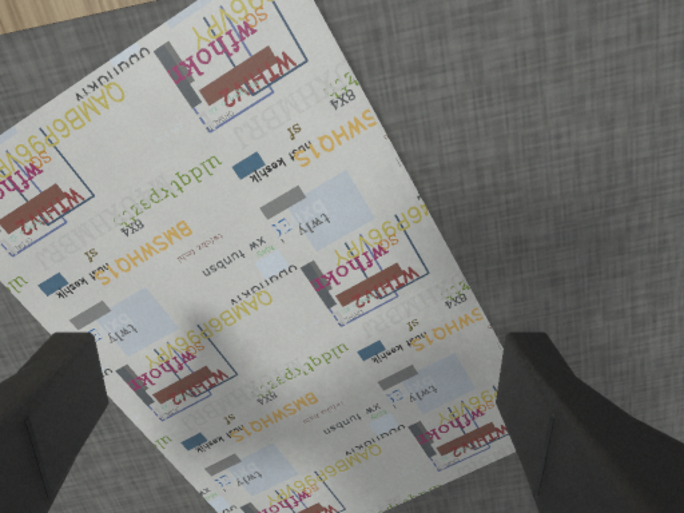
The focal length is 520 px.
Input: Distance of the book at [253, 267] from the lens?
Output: Roughly 16.8 cm.
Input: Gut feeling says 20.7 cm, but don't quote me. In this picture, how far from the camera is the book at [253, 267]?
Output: Roughly 16.8 cm.
